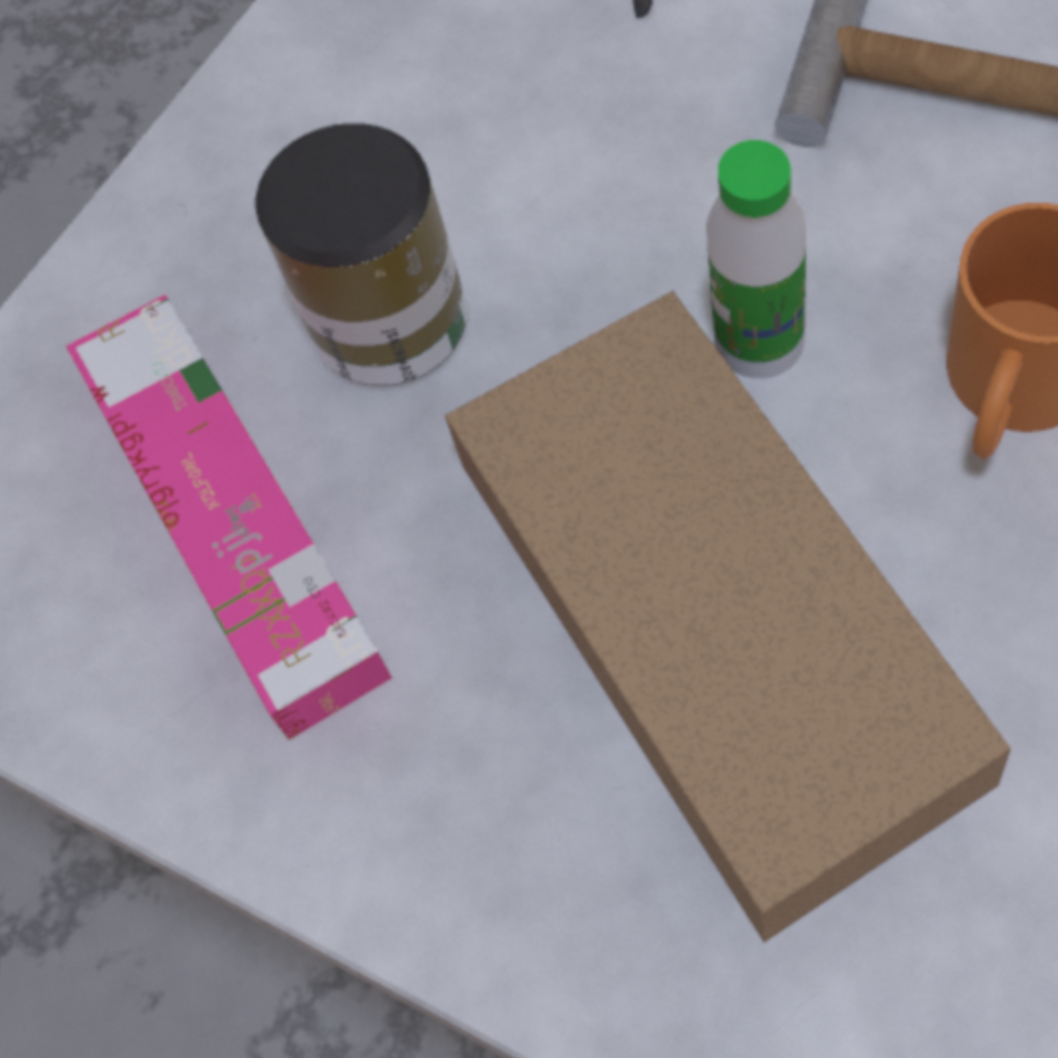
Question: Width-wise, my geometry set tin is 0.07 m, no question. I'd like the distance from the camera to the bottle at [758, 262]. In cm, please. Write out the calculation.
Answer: True size ≈ 4.1 cm
Opposite edges: (708, 259), (805, 259)
Size in pixels = 805 - 708 = 97 px
Focal length ≈ 1820 px
Depth = focal length × true size / size in pixels = 1820 × 4.1 / 97 = 76.9 cm
